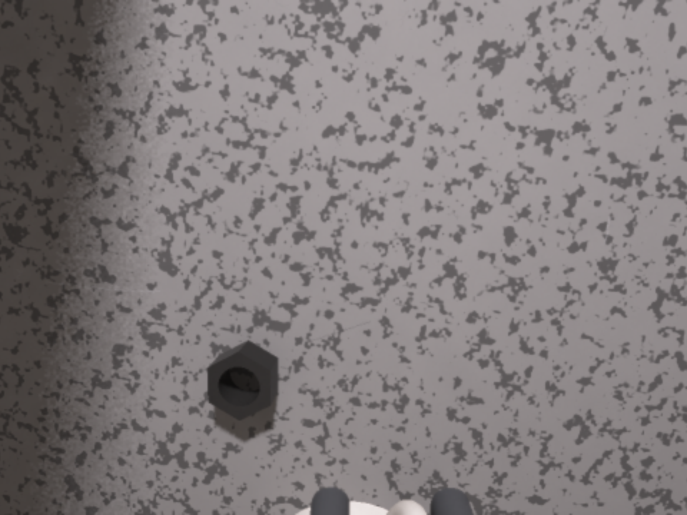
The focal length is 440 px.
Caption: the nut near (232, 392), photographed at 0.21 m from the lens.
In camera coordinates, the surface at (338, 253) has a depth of 0.2 m.
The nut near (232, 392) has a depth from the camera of 0.21 m.
